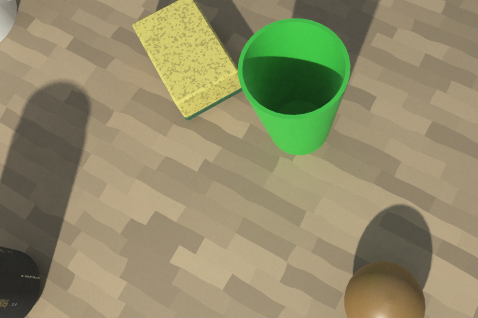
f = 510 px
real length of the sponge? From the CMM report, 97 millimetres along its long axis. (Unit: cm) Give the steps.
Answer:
Physical size = 9.7 cm, as given
No estimate is needed, so the answer is 9.7 cm.
